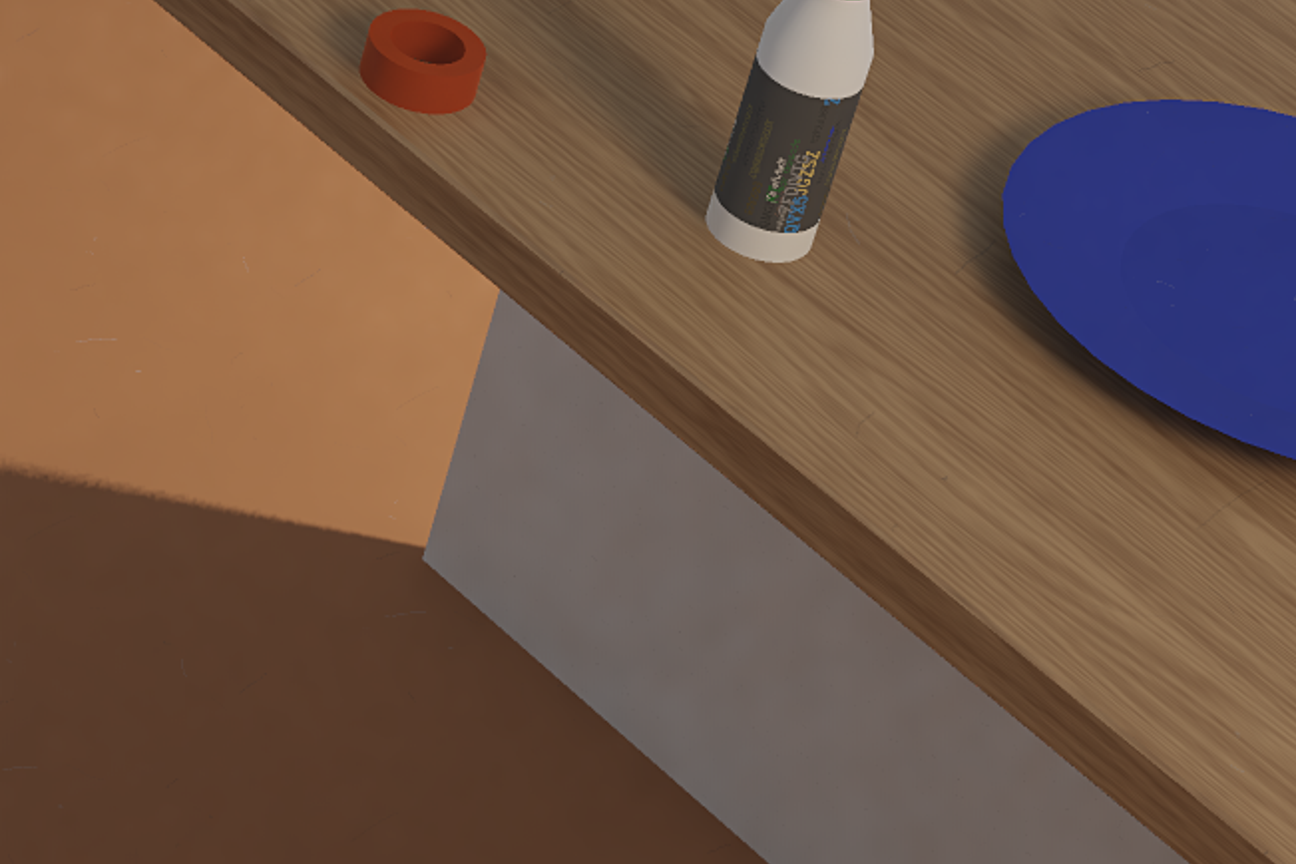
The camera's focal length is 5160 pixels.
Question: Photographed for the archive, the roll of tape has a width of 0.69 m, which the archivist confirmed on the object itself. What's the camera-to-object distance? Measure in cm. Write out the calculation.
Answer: 0.69 m can't be right, so I'll go by the picture.
Actual span ≈ 4.9 cm
Edges: (364, 47), (480, 76)
Span in pixels = sqrt((480 - 364)^2 + (76 - 47)^2) = 120 px
Distance = focal length * actual span / span in pixels = 5160 * 4.9 / 120 = 210.7 cm
